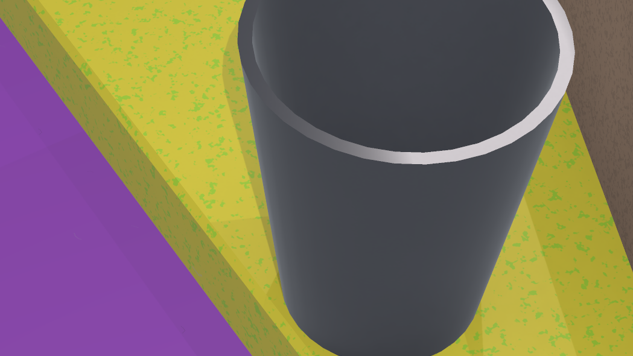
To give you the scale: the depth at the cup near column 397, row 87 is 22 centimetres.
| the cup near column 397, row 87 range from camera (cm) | 22 |
